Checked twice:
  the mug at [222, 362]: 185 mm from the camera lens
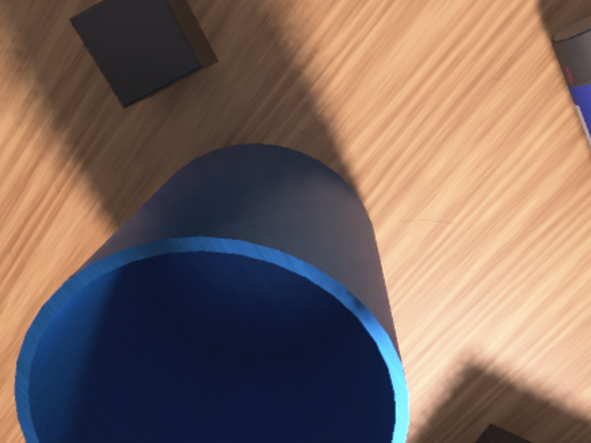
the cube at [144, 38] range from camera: 142 mm.
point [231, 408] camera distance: 165 mm.
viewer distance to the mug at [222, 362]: 185 mm.
